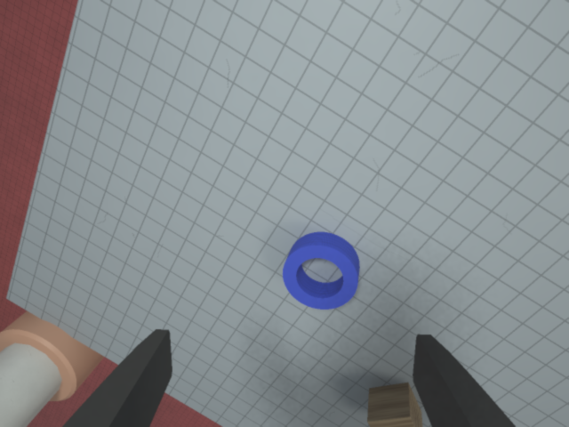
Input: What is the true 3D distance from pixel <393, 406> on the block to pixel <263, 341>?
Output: 110 mm.
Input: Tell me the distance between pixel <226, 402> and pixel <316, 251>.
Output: 201 mm.
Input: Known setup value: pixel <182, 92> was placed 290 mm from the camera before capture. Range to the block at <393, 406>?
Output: 338 mm.
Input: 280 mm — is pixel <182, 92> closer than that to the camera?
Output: No.
